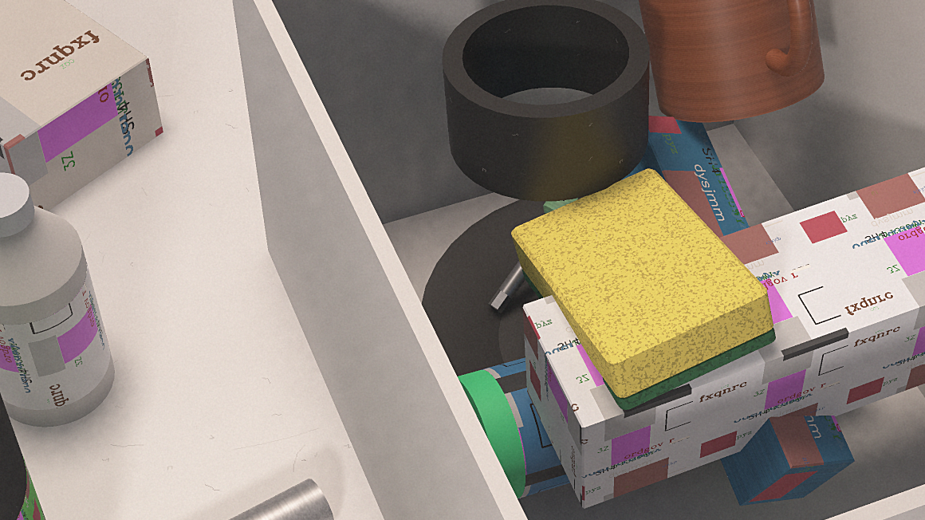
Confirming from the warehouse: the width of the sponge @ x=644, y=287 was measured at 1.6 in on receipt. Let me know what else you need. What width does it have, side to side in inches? 1.6 in
